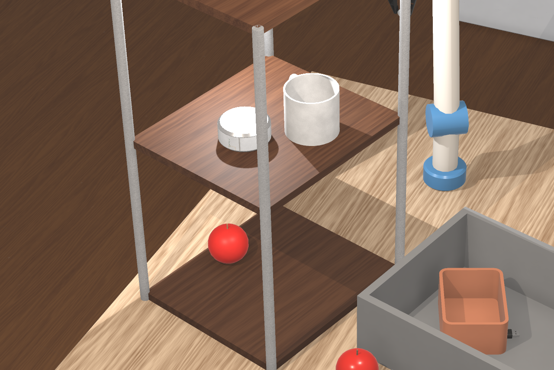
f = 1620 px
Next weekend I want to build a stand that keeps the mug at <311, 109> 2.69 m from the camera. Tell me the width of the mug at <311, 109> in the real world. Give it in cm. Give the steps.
Distance ~ 255.4 cm
Edge pixels: (284, 110), (339, 109)
Size in the image = sqrt((339 - 284)**2 + (110 - 109)**2) = 55 px
Actual size = distance * size in the image / focal length = 255.4 * 55 / 1620 = 8.7 cm
